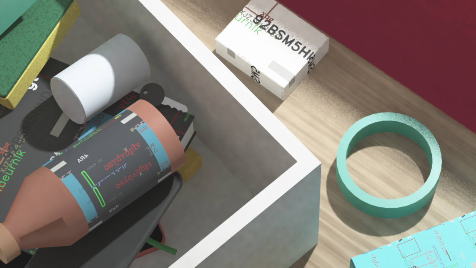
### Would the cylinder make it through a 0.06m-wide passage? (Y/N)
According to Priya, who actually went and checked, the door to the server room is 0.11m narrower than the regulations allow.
Y

